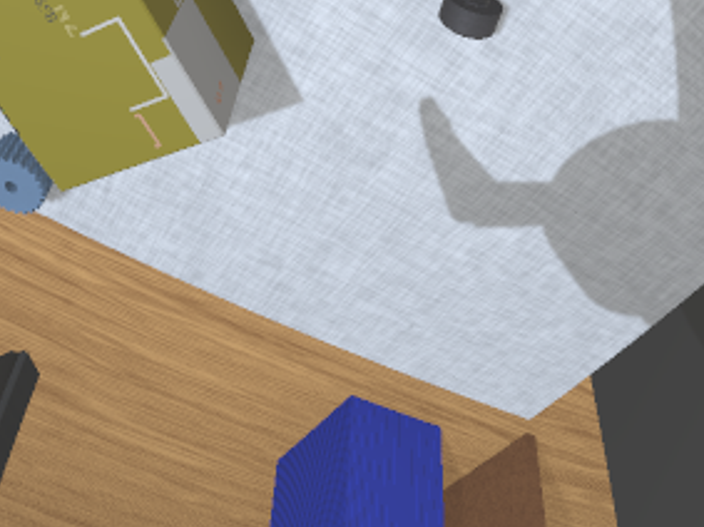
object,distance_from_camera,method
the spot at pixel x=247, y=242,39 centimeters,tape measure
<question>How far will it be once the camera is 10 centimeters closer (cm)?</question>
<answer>29 centimeters.</answer>
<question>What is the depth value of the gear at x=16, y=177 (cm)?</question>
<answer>About 34 centimeters.</answer>
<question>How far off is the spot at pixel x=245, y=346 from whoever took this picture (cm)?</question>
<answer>About 191 centimeters.</answer>
